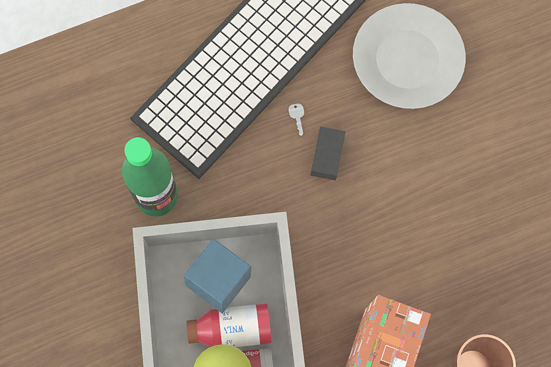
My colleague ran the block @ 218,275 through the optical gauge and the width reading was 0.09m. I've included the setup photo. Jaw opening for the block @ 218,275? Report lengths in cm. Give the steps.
True size = 9.0 cm (from the question)
No estimate is needed, so the answer is 9.0 cm.
